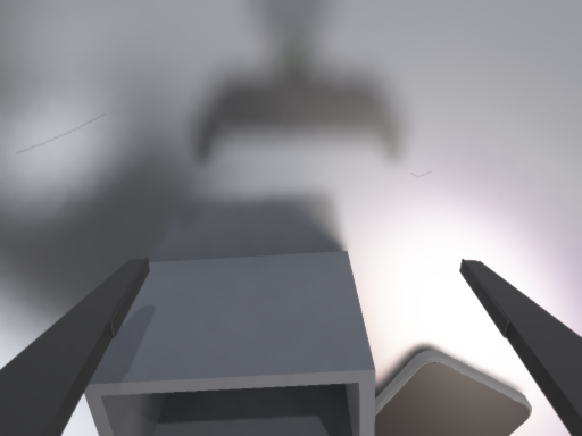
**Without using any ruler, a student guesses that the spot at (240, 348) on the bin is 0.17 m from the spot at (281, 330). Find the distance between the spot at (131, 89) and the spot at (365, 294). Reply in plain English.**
Close to 0.136 m.

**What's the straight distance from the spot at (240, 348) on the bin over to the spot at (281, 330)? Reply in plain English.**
Just about 0.015 m.

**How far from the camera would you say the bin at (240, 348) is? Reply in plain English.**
0.149 m from the camera.

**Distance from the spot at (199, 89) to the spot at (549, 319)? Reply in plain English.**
Somewhere around 0.139 m.

